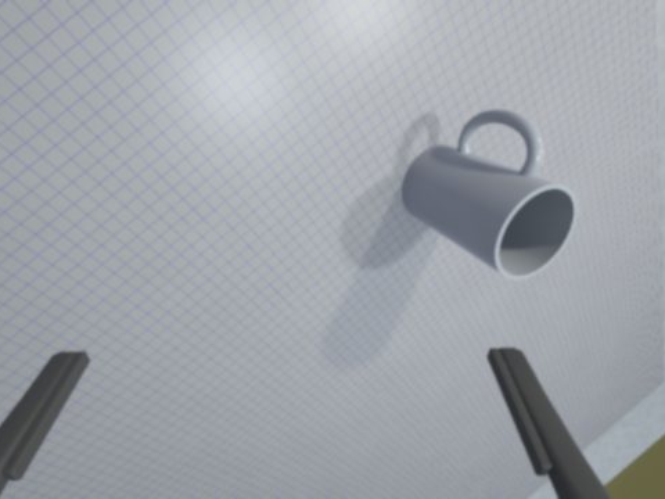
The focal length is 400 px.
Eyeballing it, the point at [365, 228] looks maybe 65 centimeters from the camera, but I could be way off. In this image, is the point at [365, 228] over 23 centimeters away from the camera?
yep

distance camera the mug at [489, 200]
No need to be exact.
26 centimeters

